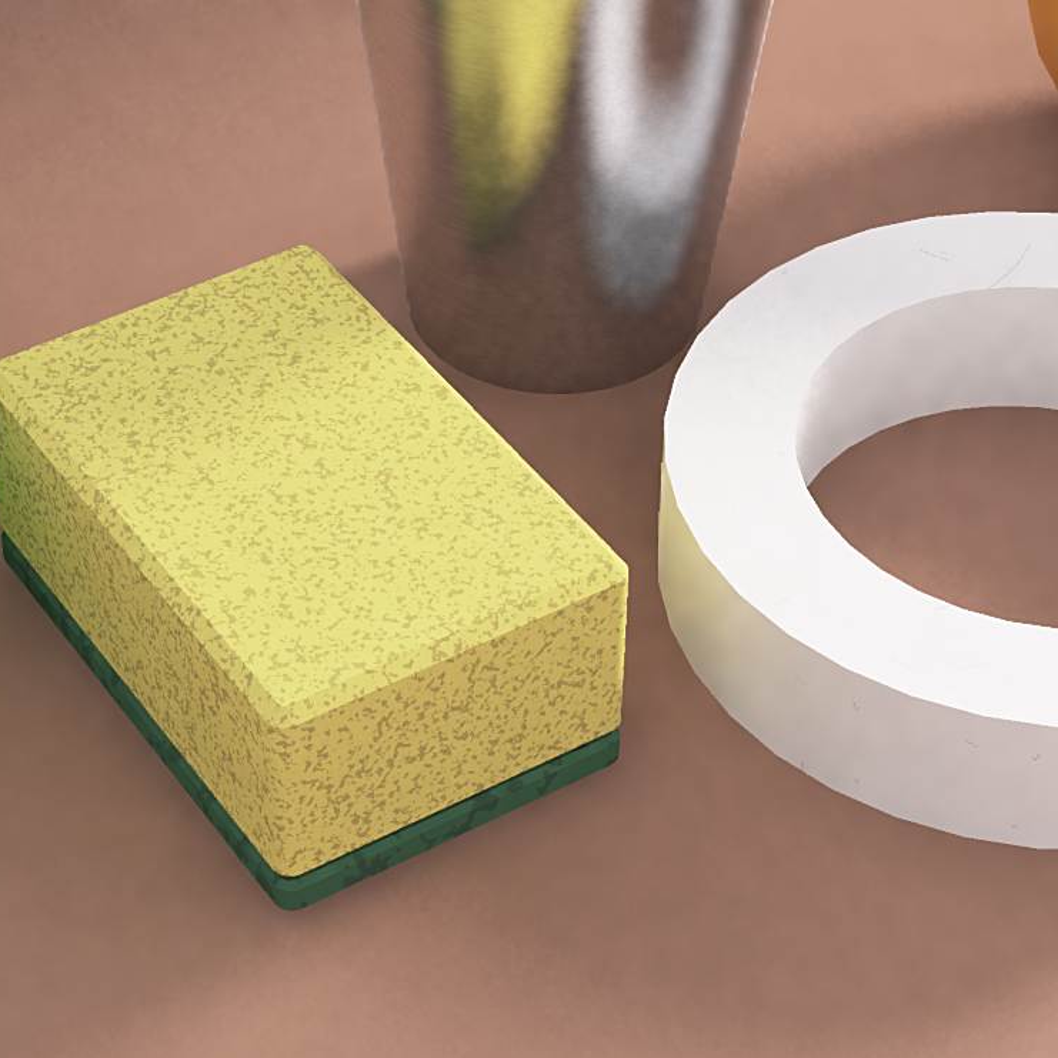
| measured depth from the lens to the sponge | 462 millimeters |
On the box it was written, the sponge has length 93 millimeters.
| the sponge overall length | 93 millimeters |
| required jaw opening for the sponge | 66 millimeters |
